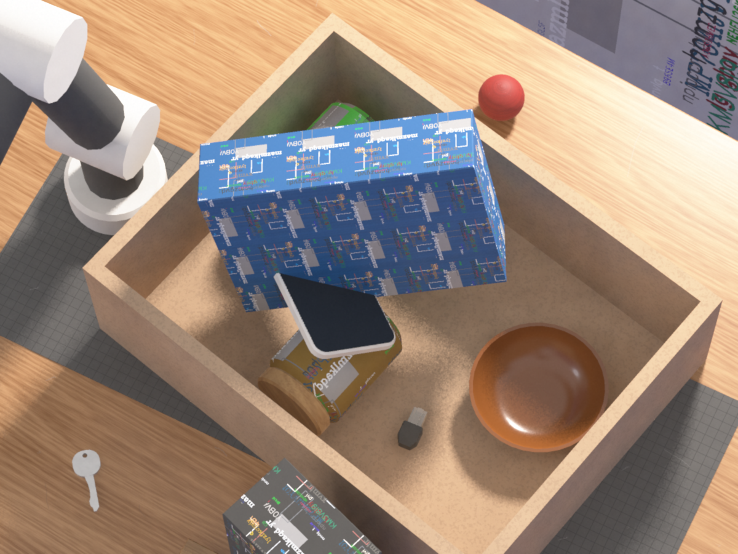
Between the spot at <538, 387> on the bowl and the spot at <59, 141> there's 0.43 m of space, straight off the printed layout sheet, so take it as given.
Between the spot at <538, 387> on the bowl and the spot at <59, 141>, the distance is 0.43 m.
